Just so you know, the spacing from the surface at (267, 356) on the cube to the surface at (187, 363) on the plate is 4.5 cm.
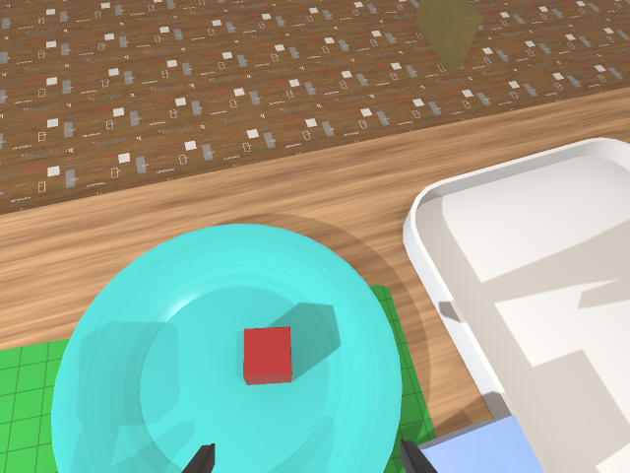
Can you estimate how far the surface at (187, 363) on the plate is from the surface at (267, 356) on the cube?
From what you told me, 4.5 cm.
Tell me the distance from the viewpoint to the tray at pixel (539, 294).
The camera is 23 cm from the tray at pixel (539, 294).
